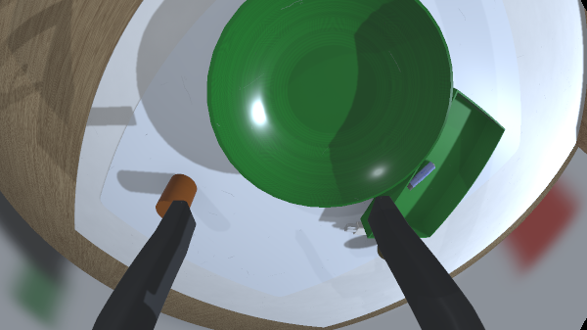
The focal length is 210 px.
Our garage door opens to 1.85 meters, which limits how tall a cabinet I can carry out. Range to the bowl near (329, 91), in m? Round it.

approximately 0.17 meters

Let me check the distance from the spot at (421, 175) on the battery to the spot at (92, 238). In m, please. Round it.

approximately 0.63 meters

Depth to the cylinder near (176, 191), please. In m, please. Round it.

approximately 0.19 meters

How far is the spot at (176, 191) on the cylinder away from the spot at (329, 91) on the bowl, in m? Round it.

approximately 0.17 meters

